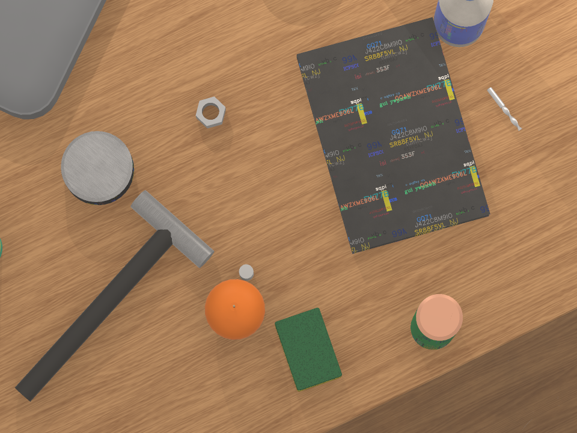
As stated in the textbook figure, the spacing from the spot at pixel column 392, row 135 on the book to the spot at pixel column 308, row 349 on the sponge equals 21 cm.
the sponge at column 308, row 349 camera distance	204 cm
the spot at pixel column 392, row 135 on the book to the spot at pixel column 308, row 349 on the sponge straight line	21 cm
